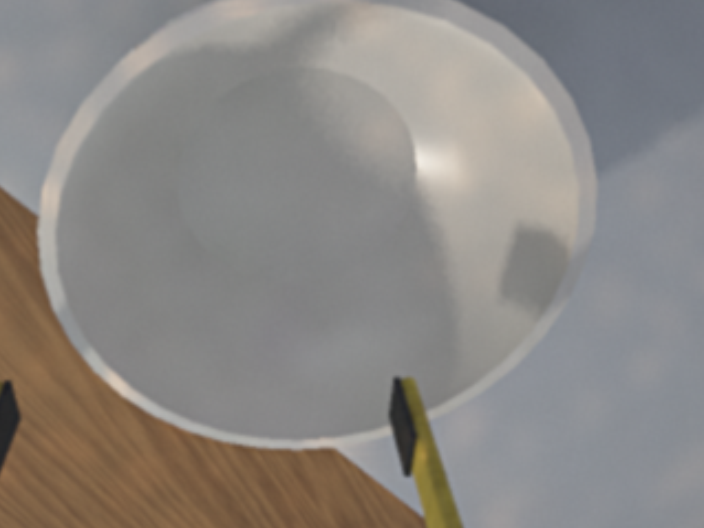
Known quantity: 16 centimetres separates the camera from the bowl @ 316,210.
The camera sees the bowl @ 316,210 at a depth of 16 centimetres.
